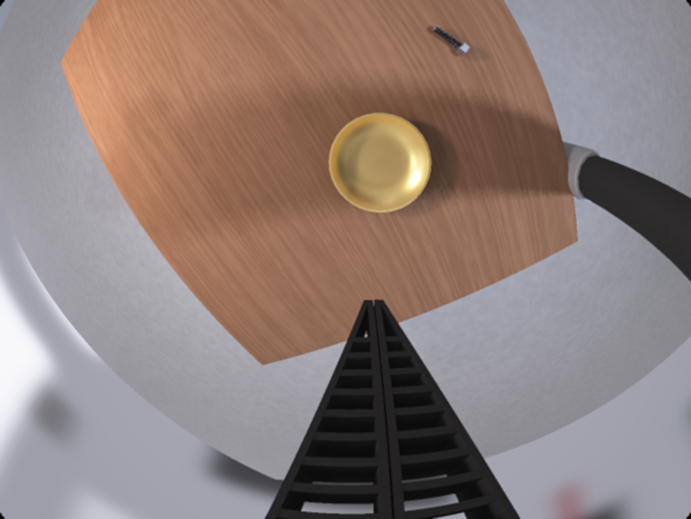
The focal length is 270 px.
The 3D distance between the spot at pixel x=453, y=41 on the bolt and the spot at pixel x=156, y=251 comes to 1845 millimetres.
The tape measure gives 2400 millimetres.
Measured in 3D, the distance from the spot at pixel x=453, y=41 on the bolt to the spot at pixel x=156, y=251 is 2400 millimetres.
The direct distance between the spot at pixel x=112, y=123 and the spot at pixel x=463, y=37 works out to 775 millimetres.
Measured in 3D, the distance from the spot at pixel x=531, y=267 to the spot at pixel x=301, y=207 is 1876 millimetres.
